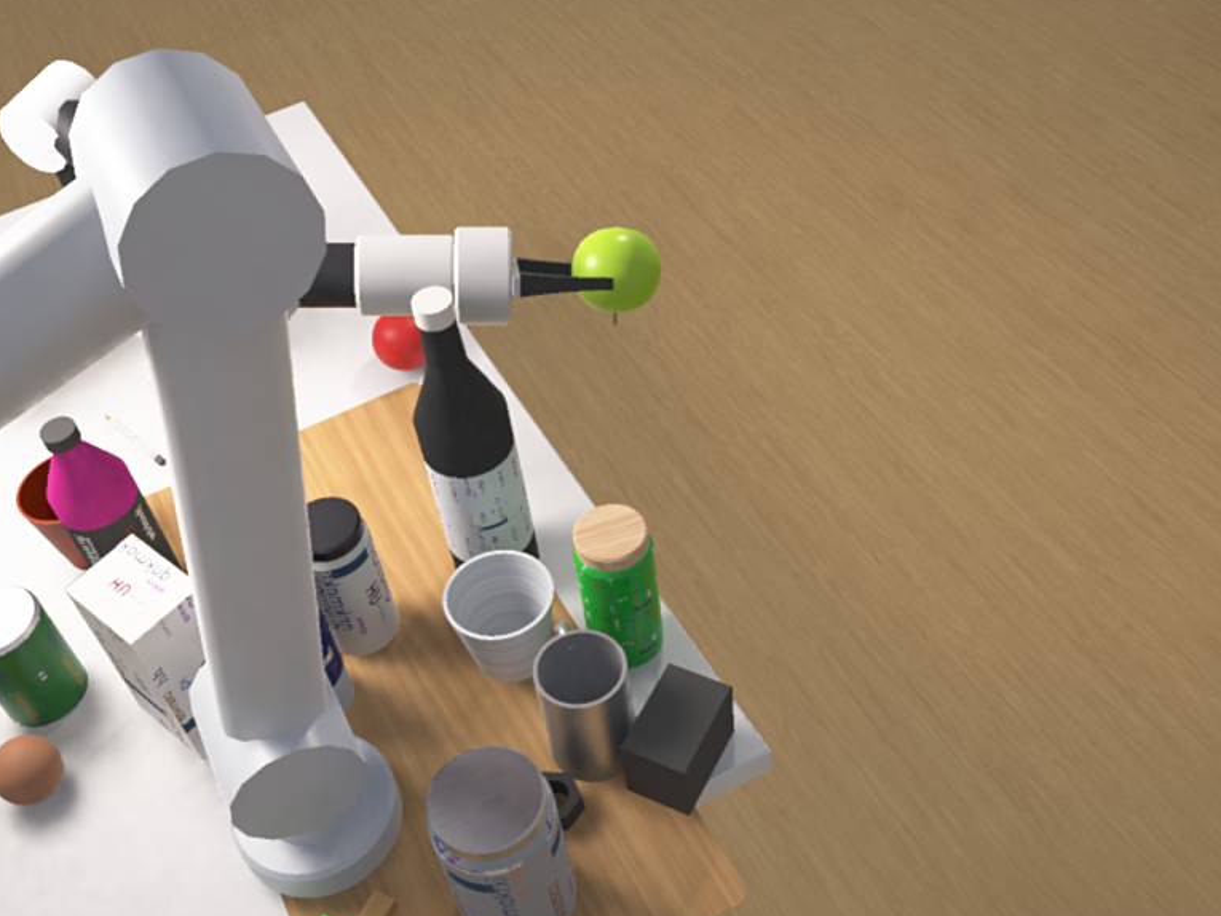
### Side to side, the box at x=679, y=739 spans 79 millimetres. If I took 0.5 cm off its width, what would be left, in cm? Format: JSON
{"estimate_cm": 7.4}

